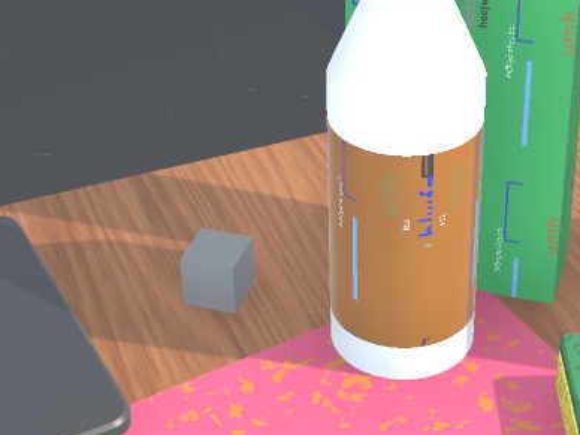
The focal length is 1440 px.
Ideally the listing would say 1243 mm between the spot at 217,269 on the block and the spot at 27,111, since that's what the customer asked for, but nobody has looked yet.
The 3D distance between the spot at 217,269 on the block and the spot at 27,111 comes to 1536 mm.
